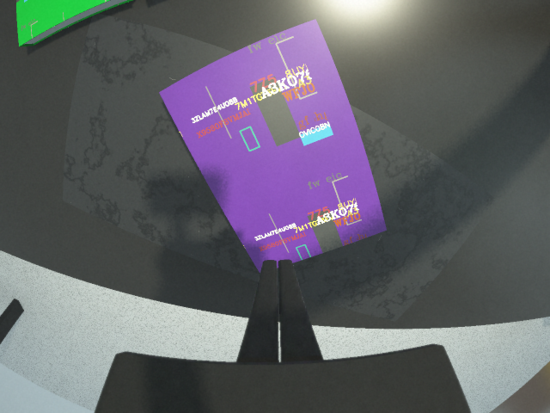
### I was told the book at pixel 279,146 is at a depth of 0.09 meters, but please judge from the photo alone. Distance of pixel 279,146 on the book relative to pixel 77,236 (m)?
roughly 0.296 meters

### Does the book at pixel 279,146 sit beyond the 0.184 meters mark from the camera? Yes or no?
Yes

